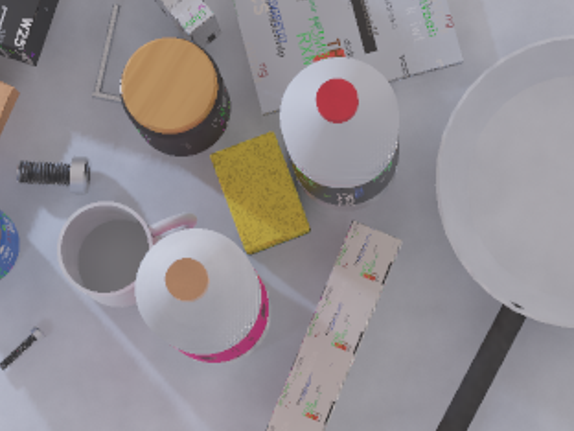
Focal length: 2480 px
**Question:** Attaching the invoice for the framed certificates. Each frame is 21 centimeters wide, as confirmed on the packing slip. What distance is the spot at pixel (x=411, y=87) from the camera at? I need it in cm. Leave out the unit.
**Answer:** 206

